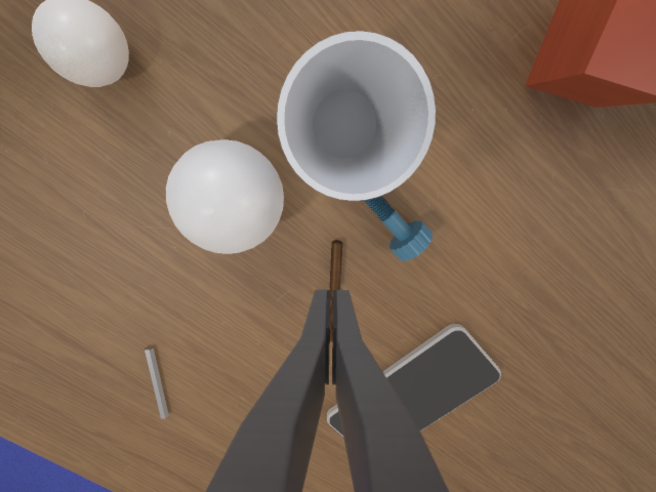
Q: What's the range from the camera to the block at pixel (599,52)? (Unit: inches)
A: 6.5 in.
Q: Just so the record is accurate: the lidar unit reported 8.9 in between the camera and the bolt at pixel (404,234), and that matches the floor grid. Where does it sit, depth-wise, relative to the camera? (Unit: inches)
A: 8.9 in.
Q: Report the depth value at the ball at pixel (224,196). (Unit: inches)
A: 6.7 in.
